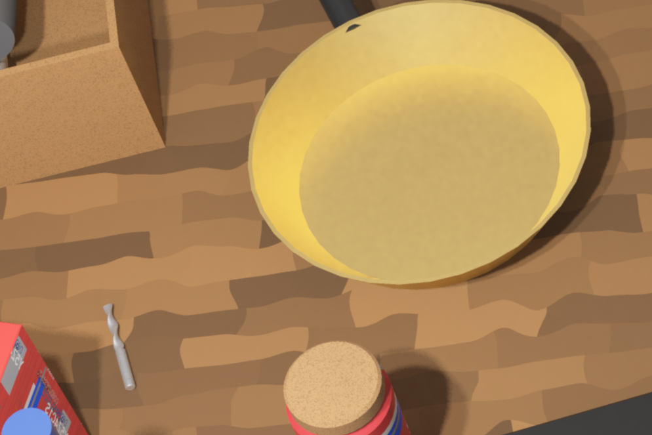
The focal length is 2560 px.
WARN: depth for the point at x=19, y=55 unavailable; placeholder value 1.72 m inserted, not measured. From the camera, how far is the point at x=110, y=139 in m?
1.85 m
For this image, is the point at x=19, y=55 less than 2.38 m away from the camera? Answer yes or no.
yes
